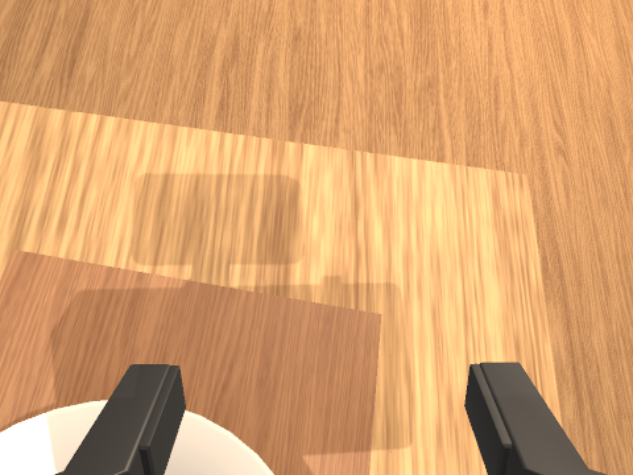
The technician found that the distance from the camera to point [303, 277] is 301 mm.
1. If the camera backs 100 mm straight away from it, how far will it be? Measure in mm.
401 mm
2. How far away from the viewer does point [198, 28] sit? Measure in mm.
Approximately 1038 mm
